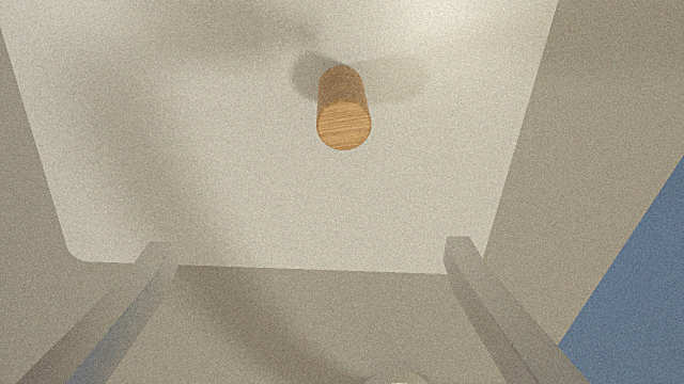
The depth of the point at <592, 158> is 40.9 cm.
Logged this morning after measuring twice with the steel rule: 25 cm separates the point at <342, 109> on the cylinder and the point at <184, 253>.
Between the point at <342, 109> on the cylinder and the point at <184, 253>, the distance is 25 cm.
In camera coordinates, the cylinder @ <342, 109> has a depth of 29 cm.
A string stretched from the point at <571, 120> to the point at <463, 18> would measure 13.4 cm.
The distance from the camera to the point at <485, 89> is 37 cm.
